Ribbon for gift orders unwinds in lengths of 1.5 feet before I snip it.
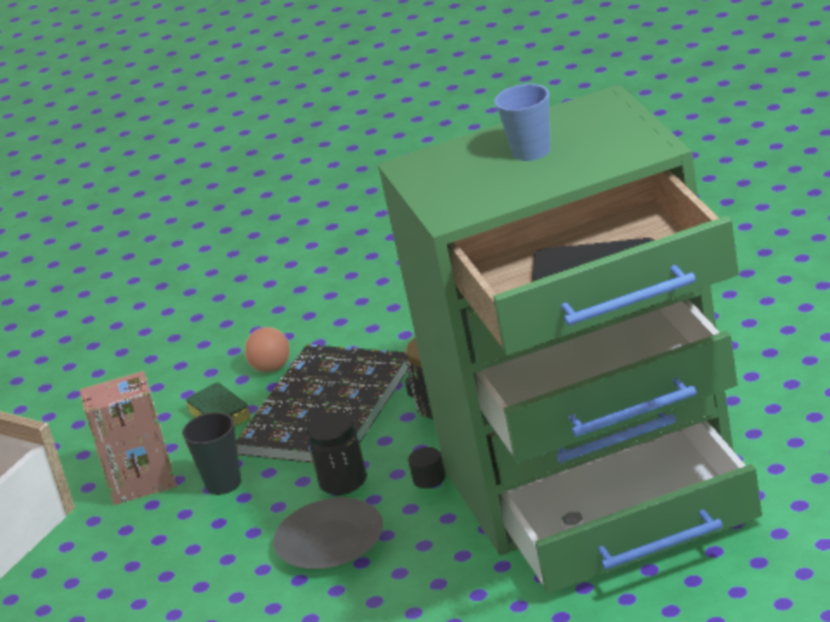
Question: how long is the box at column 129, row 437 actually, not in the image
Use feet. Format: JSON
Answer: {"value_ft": 0.6}

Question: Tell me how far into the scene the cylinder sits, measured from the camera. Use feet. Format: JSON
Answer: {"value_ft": 9.8}

